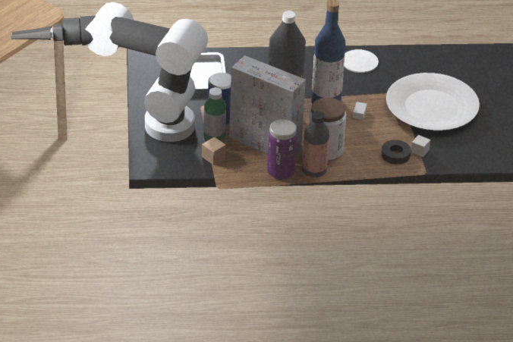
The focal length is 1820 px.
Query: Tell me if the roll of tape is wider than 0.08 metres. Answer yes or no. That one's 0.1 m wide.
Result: Yes
